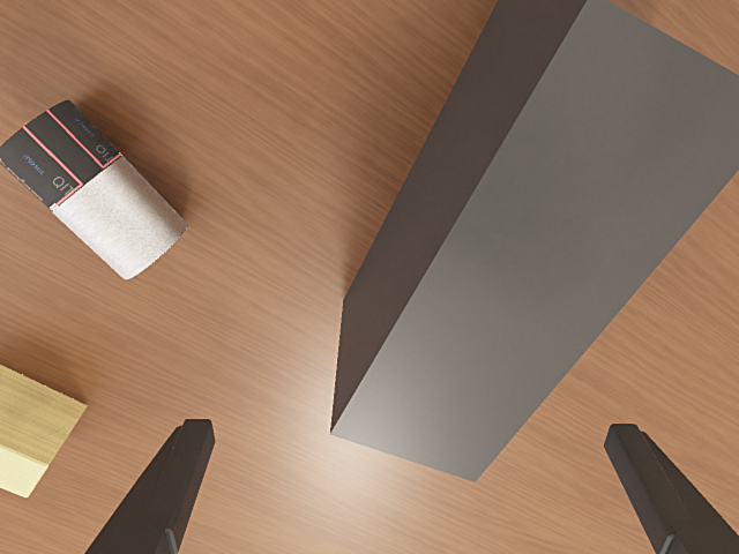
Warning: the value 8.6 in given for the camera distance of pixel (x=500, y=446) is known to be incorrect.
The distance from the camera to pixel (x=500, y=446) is 7 in.
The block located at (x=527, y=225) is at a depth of 5.4 in.
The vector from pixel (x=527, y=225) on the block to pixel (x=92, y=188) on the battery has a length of 5.9 in.
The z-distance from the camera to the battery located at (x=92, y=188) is 7.4 in.
